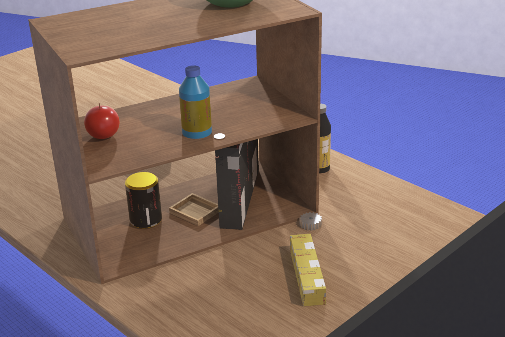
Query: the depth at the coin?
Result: about 1.64 m
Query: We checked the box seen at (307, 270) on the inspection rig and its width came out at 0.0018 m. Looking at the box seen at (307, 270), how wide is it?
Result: 0.0018 m can't be right. It looks like about 0.05 m.
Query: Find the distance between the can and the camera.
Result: about 1.73 m
